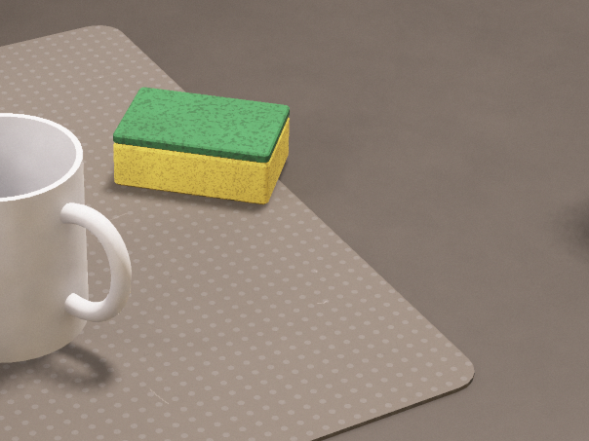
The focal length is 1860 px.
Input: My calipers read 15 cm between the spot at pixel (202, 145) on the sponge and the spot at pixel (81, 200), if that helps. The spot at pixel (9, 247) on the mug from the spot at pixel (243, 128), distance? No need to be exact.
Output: Approximately 23 cm
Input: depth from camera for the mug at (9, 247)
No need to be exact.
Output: Approximately 95 cm
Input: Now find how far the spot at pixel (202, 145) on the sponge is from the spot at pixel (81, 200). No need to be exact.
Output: 15 cm
